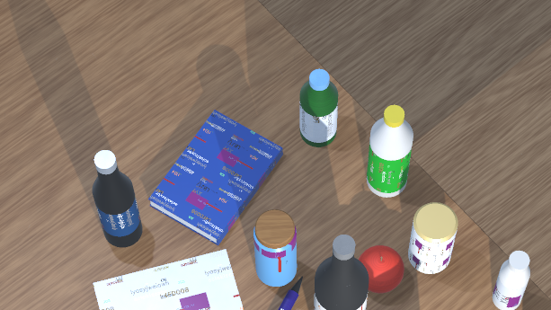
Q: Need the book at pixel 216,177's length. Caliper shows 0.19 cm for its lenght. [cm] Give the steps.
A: 0.19 cm can't be right, so I'll go by the picture.
Depth ≈ 233.0 cm
Endpoints: (181, 224), (249, 129)
Apparent size = √((249 - 181)² + (224 - 129)²) = 117 px
Focal length ≈ 1500 px
Physical size = depth · apparent size / focal length = 233.0 · 117 / 1500 = 18.2 cm
